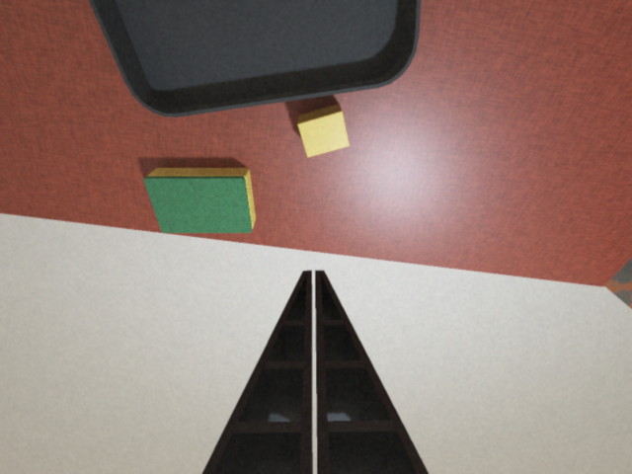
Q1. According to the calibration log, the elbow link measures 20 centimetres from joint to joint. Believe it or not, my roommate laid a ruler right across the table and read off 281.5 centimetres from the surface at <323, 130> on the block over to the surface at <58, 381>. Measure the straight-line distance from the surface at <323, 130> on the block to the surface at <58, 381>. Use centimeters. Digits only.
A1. 281.5

